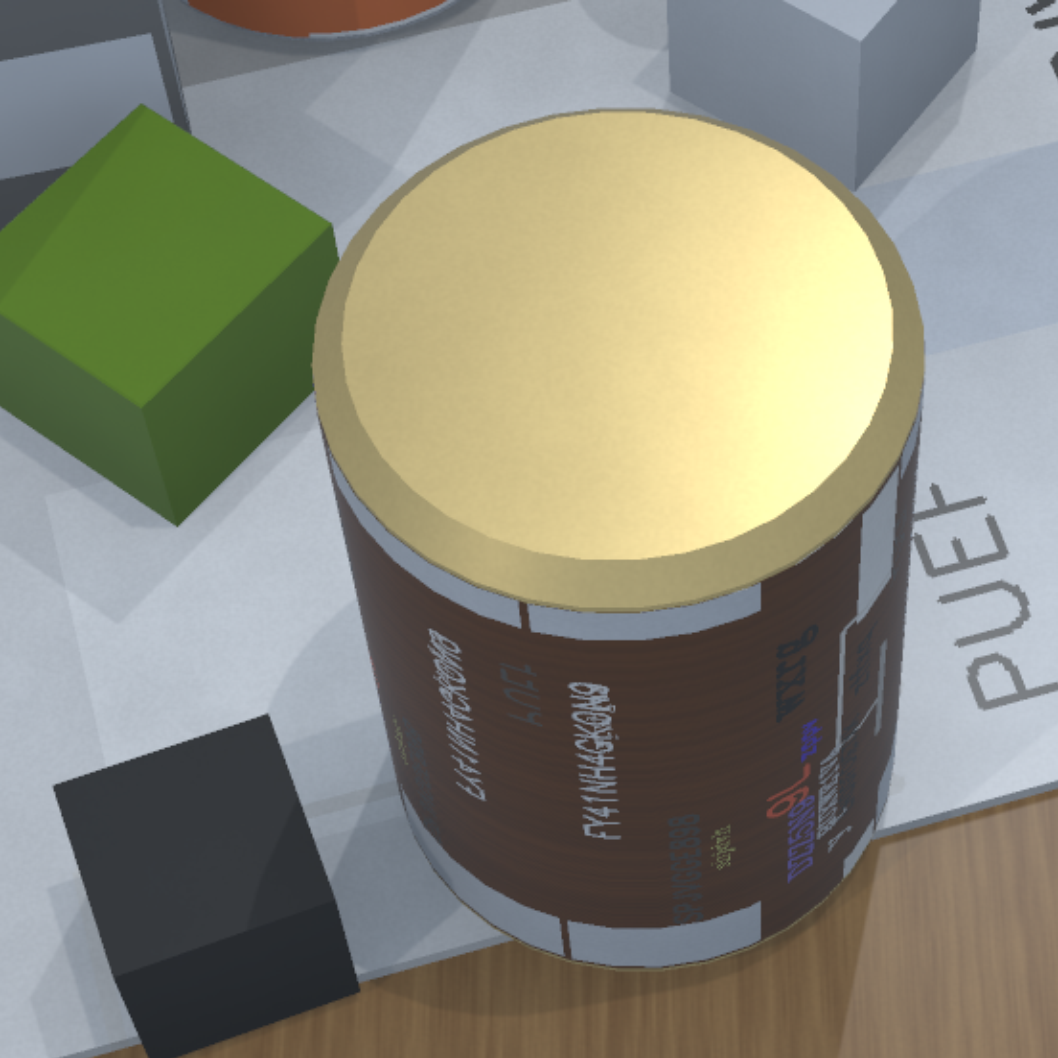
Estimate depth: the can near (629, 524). 35.9 cm
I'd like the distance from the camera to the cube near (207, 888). 42.1 cm
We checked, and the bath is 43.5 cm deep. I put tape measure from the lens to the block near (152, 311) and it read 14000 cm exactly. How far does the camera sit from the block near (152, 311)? That 14000 cm doesn't fit this picture. I'd estimate 46.6 cm.
